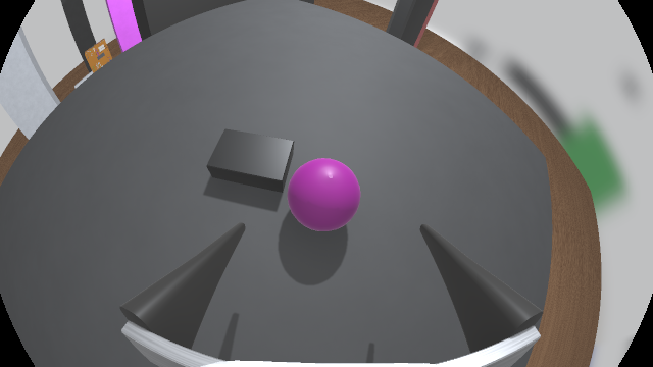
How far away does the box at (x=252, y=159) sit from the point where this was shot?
0.194 m.
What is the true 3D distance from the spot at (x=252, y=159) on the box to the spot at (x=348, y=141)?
0.118 m.
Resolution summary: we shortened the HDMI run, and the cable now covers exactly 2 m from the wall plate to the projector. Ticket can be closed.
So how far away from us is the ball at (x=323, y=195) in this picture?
0.149 m.
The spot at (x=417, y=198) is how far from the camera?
0.233 m.
